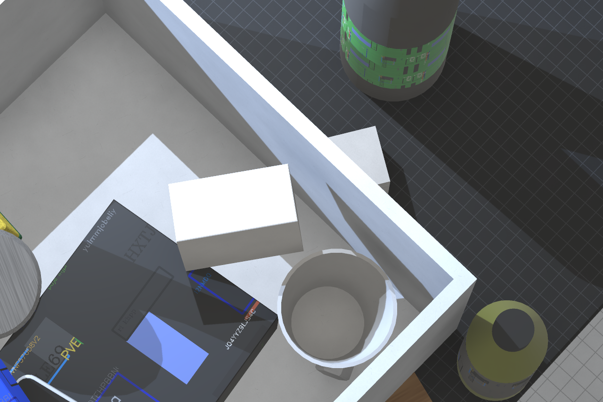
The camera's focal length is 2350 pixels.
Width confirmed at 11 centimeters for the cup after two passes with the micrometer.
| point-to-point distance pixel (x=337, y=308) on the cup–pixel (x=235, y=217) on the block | 19 centimeters |
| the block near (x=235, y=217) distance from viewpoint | 211 centimeters |
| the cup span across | 11 centimeters |
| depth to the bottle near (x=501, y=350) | 211 centimeters |
